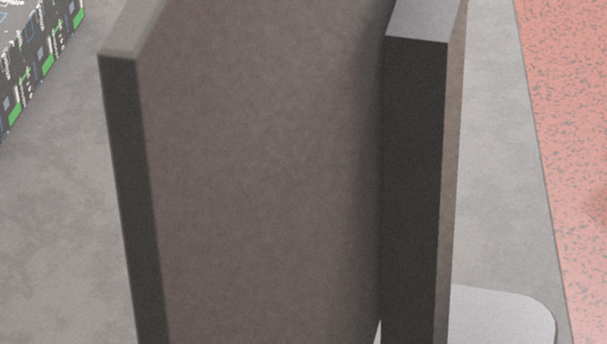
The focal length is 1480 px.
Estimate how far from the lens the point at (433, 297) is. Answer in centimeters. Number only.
67.1

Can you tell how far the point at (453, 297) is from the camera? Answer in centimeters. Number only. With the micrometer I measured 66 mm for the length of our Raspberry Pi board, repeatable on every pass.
84.7

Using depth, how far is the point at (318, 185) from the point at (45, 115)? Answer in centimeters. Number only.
53.2

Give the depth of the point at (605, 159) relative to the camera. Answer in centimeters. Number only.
210.7

